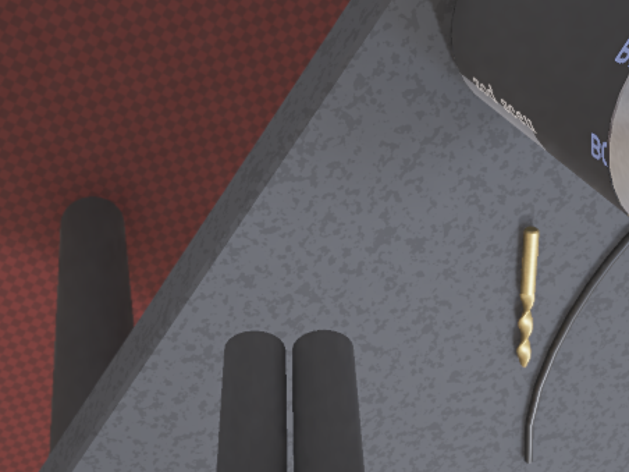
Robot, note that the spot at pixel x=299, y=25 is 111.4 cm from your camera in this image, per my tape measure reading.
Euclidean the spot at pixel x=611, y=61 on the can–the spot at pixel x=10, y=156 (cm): 102.1
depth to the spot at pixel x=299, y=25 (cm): 111.4
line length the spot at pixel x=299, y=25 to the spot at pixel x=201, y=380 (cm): 84.3
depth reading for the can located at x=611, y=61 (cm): 20.7
